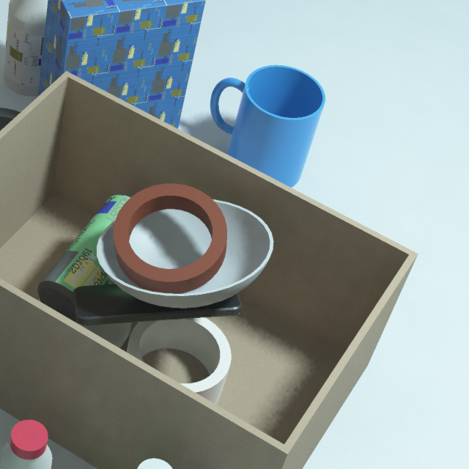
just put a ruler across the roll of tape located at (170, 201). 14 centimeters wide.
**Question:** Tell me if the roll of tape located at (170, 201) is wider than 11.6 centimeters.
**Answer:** yes

